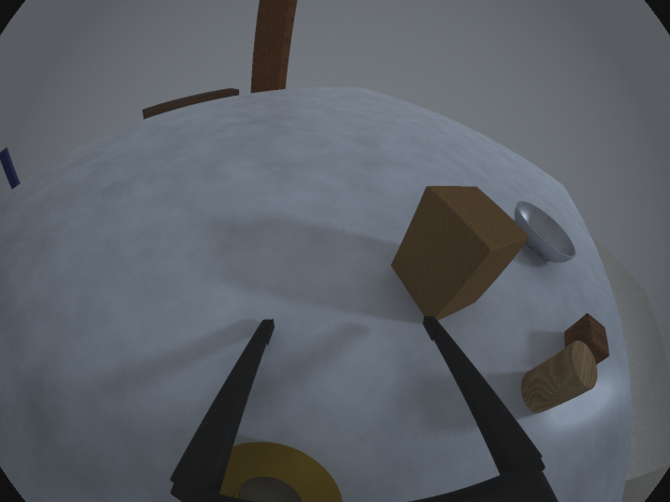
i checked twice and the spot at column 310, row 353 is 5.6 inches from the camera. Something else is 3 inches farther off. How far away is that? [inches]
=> 8.6
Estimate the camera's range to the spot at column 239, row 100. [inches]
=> 21.7
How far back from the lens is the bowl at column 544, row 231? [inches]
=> 11.7
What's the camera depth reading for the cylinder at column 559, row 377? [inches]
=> 4
